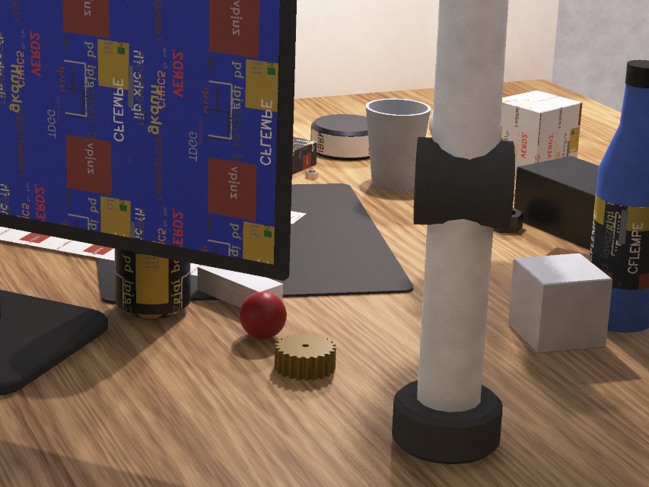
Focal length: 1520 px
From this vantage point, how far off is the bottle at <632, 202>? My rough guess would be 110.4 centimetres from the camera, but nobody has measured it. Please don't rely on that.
roughly 128.2 centimetres
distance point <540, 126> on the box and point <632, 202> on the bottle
roughly 42.1 centimetres
